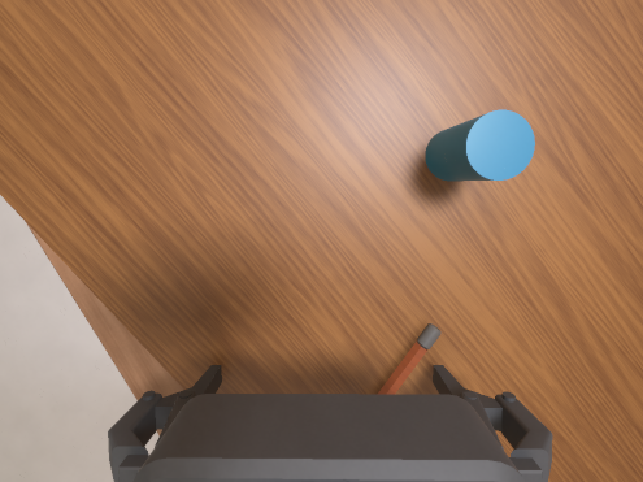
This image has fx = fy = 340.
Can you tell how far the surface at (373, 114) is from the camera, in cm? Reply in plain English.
15cm.
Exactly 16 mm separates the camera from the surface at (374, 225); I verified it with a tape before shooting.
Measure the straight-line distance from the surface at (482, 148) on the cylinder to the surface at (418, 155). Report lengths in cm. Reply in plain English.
Roughly 4cm in a straight line.
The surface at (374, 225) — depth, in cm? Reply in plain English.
That 16 mm doesn't fit this picture. I'd estimate 16cm.
